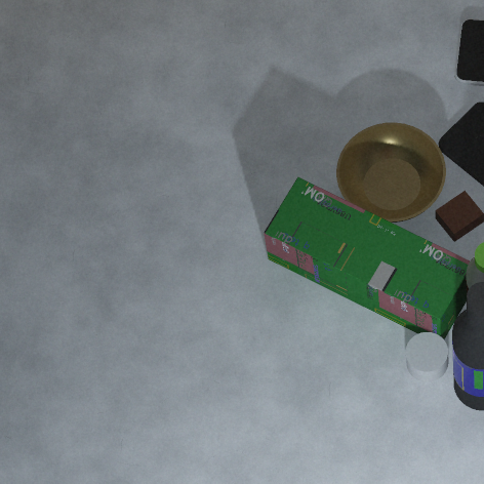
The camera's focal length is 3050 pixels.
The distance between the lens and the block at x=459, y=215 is 317 cm.
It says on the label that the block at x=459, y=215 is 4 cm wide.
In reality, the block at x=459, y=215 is 4 cm wide.
